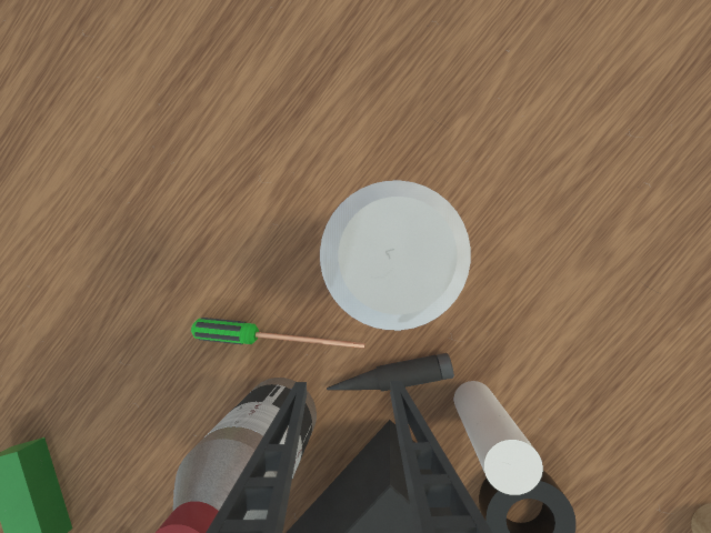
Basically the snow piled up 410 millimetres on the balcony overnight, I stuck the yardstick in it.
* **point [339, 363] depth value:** 259 millimetres
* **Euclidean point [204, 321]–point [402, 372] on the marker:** 152 millimetres
